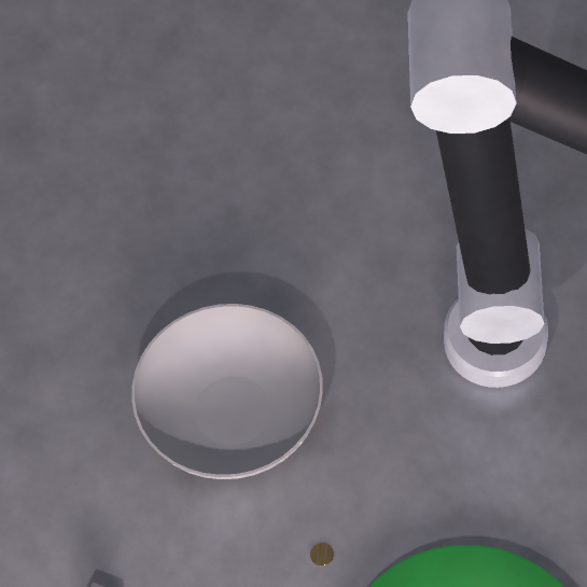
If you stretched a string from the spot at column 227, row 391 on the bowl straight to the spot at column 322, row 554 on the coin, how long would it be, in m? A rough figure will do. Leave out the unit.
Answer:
0.2
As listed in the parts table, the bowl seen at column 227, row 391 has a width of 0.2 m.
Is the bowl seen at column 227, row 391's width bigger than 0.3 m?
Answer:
No.
